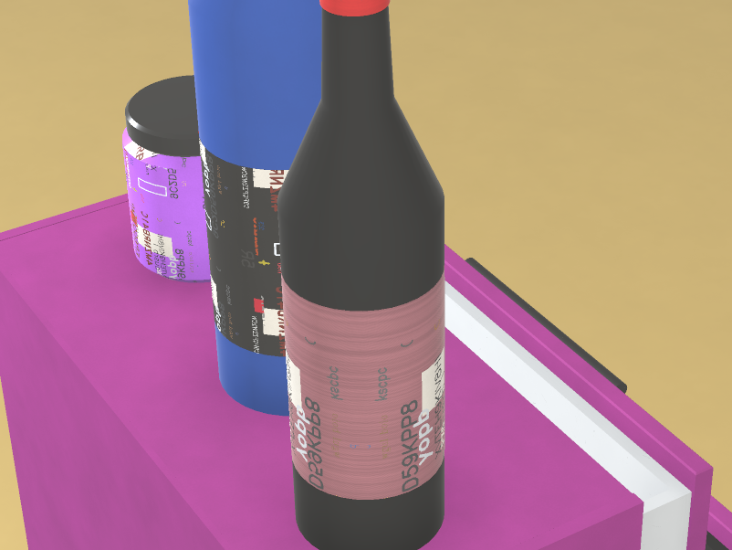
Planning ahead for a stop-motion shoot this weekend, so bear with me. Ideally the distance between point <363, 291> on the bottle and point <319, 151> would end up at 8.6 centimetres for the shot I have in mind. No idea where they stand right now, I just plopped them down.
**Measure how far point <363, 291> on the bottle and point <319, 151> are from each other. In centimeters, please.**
6.6 centimetres

